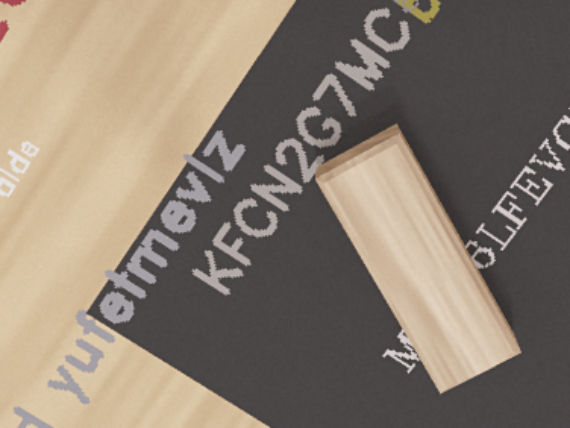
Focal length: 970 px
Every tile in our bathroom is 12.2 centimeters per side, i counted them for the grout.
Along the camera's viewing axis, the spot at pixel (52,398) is 21.4 centimeters out.
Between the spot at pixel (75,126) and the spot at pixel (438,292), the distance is 7.9 centimeters.
